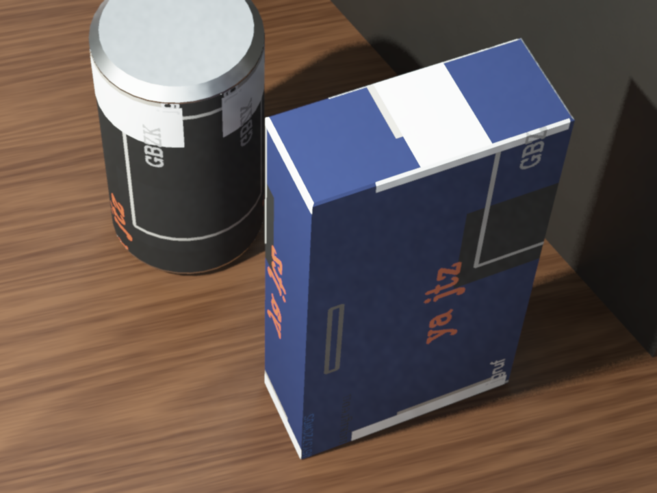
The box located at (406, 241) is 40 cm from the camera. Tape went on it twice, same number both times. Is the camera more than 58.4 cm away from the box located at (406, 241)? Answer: no
